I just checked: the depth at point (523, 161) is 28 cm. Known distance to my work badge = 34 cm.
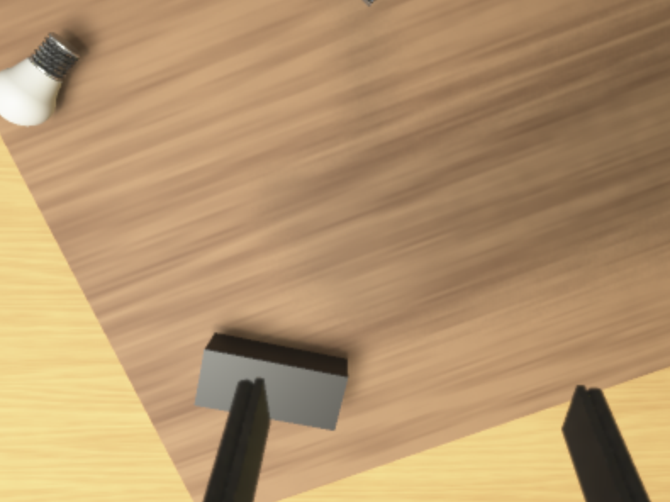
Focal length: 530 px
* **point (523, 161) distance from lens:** 28 cm
